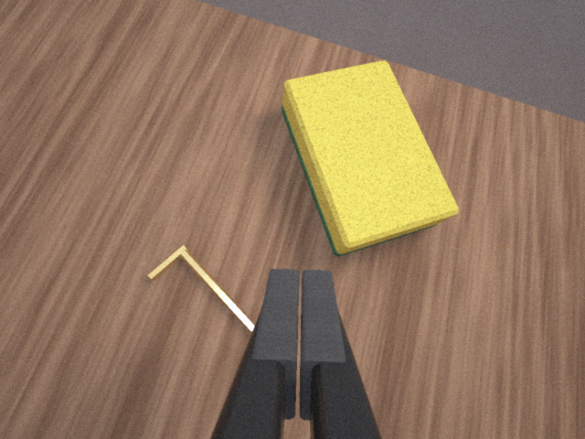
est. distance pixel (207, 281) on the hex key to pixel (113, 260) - 2 inches.
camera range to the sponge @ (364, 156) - 6 inches.
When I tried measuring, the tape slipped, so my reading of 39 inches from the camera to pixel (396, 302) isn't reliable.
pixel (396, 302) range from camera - 6 inches.
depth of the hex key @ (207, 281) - 6 inches.
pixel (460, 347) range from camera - 6 inches.
